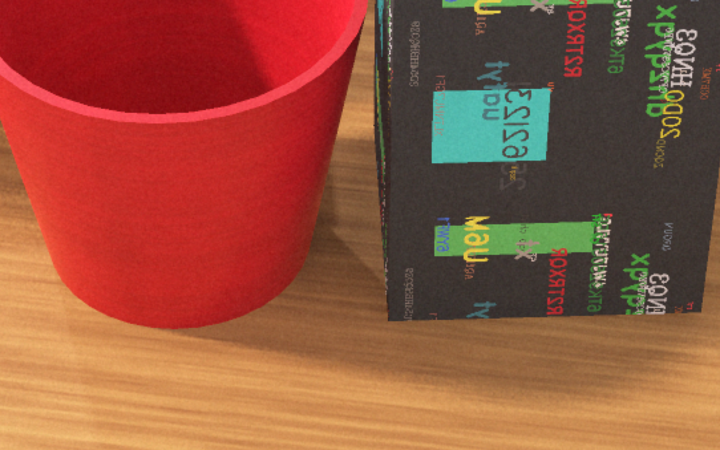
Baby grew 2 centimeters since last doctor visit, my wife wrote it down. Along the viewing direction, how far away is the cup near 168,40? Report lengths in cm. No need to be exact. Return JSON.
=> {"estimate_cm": 66}
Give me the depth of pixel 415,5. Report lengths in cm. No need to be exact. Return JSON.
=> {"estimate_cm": 57}
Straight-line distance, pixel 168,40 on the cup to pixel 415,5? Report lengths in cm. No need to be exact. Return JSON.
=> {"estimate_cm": 11}
